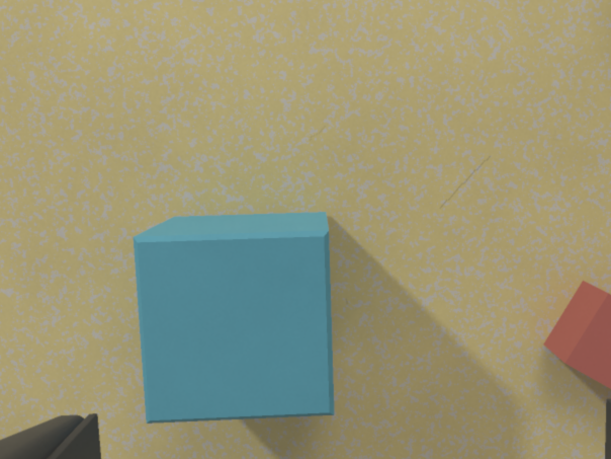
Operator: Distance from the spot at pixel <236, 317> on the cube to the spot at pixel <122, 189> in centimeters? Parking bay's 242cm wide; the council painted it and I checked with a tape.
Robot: 6.3 cm.
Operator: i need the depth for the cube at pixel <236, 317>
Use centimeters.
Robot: 14.5 cm.
